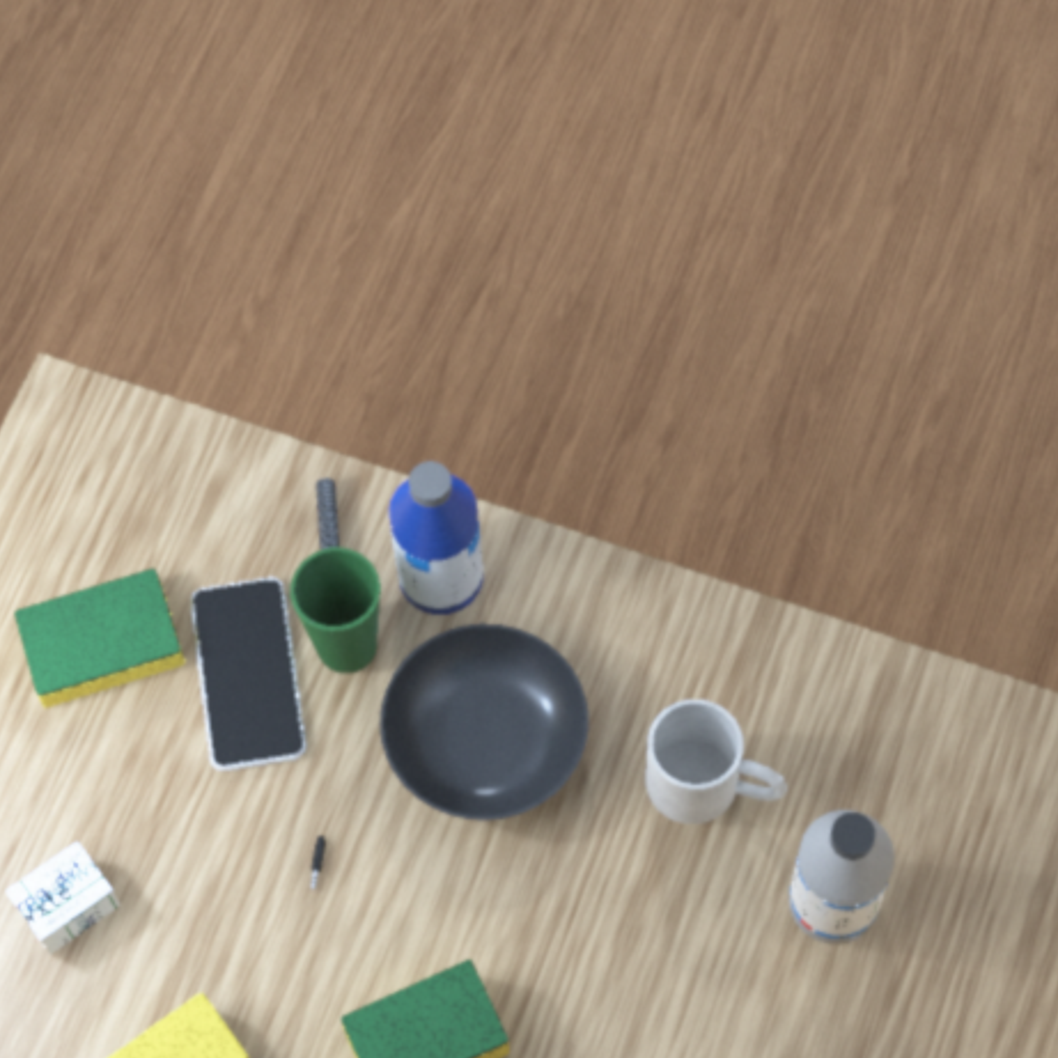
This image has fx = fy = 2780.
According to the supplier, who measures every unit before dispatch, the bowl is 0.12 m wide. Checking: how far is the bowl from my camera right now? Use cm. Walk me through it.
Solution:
True span = 12.0 cm (as stated)
Edge pixels: (412, 793), (555, 650)
Apparent span = sqrt((555 - 412)^2 + (793 - 650)^2) = 202 px
Depth = focal length * true span / apparent span = 2780 * 12.0 / 202 = 165.1 cm
